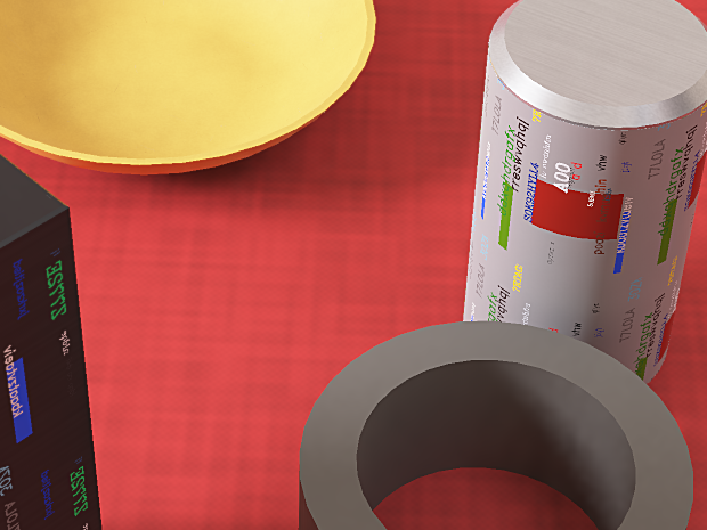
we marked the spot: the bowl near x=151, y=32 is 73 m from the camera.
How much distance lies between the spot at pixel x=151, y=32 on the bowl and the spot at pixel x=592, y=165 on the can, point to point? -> Around 25.3 centimeters.
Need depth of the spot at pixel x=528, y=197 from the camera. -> Around 54.8 centimeters.
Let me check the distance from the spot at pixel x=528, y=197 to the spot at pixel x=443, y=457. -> About 8.7 centimeters, straight-line.
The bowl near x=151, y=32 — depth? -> About 73 centimeters, going by the photo. Is 73 m a typo?
